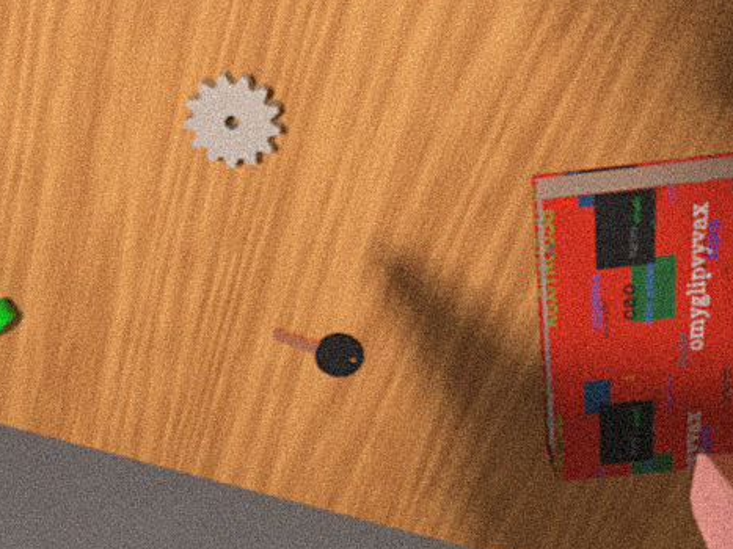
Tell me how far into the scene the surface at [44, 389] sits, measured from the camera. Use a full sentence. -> Seen from the camera, the surface at [44, 389] lies at a depth of 17.4 inches.
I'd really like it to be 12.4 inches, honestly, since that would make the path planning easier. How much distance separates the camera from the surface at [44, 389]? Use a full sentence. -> The depth at the surface at [44, 389] is 17.4 inches.
